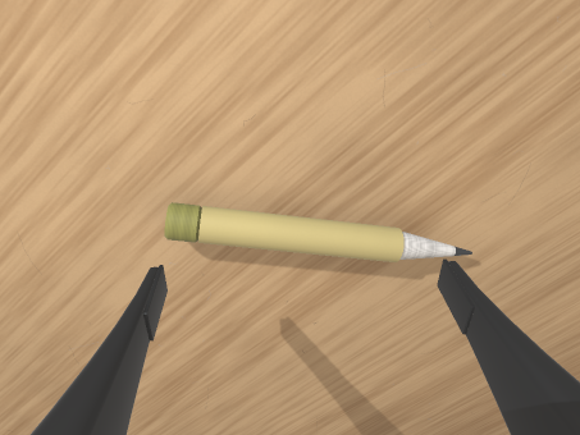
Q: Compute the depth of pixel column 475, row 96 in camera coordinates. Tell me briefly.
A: 5.7 inches, roughly.
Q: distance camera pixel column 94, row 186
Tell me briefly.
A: 5.9 inches or so.
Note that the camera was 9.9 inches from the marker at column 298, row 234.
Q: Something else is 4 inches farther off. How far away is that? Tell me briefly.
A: It works out to 13.9 inches.
